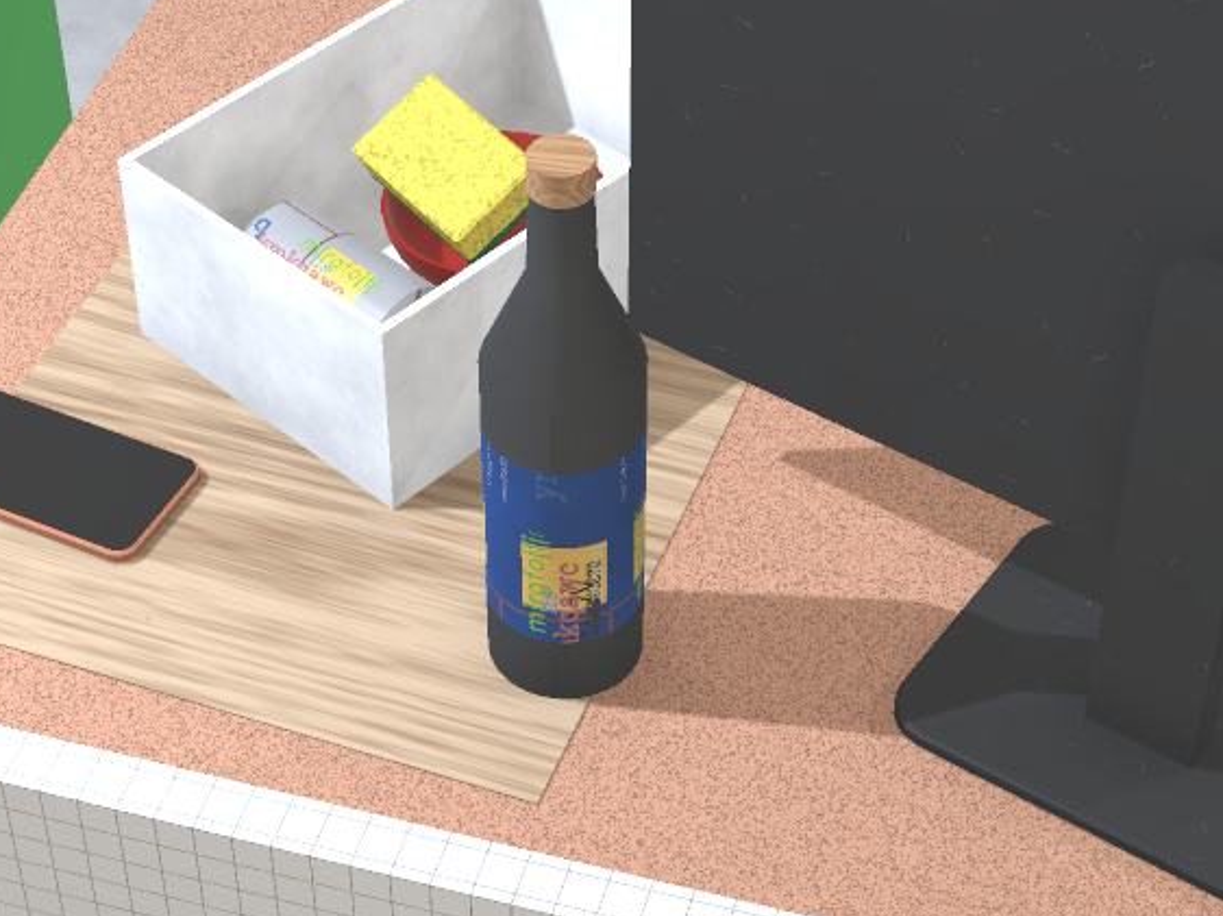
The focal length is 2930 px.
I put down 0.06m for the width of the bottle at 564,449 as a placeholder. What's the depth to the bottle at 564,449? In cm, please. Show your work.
Actual span ~ 7.3 cm
Opposite edges: (482, 415), (645, 415)
Apparent span = 645 - 482 = 163 px
Depth = focal length * actual span / apparent span = 2930 * 7.3 / 163 = 131.2 cm
